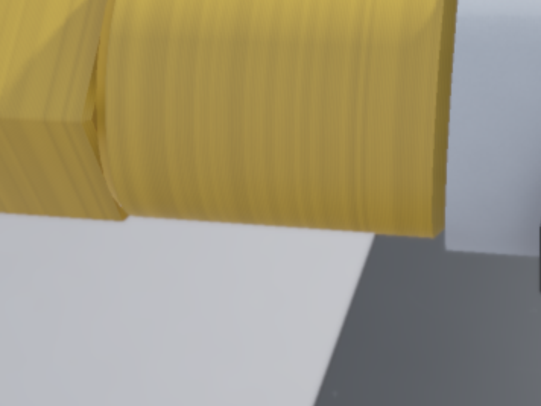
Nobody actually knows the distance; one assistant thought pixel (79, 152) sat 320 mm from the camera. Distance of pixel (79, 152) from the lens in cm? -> ~31.4 centimetres.
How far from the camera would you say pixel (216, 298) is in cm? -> ~176.7 centimetres.
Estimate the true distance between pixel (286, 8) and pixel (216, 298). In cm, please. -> ~147.7 centimetres.
